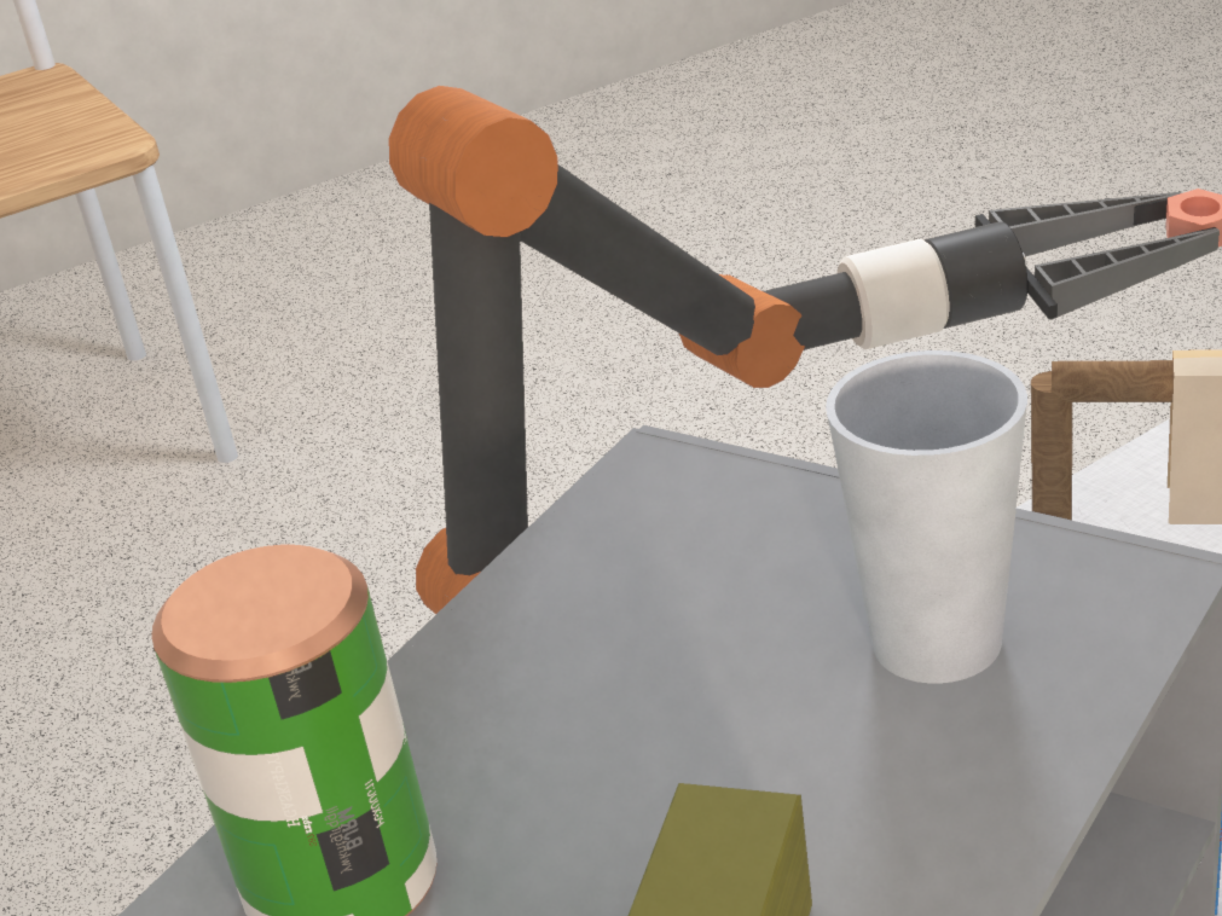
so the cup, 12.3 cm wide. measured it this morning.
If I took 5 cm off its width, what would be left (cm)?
7.3
